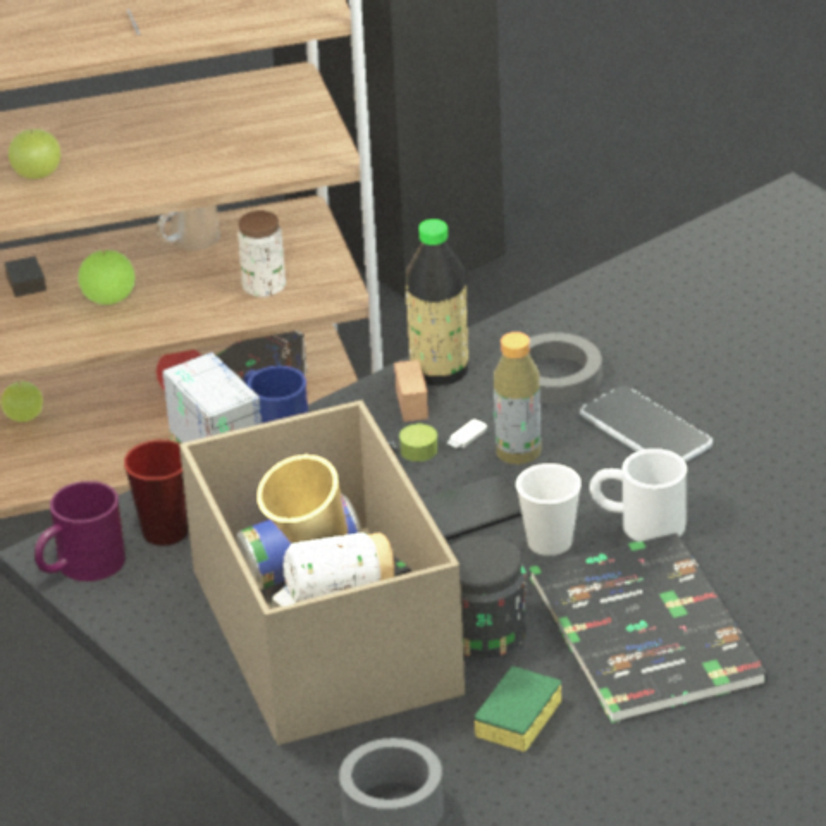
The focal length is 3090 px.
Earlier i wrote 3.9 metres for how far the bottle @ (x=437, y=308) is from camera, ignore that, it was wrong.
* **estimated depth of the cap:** 3.47 metres.
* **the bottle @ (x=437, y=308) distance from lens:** 3.53 metres.
